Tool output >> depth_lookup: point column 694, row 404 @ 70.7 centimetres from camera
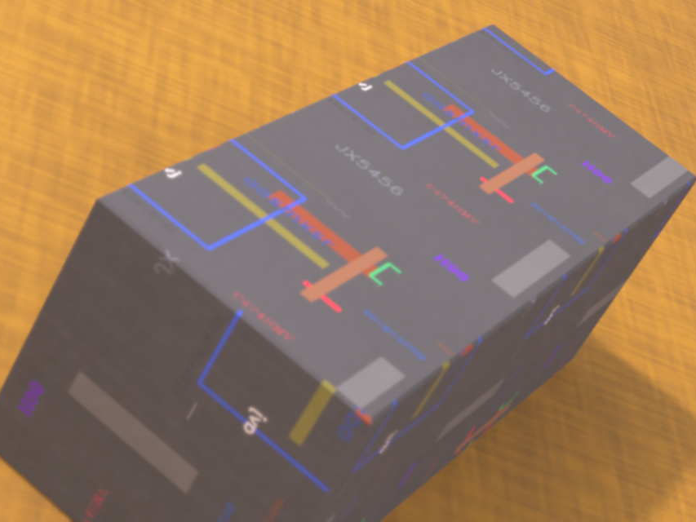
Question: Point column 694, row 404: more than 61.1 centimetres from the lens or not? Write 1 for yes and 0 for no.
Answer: 1

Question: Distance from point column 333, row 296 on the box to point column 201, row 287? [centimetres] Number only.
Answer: 3.7

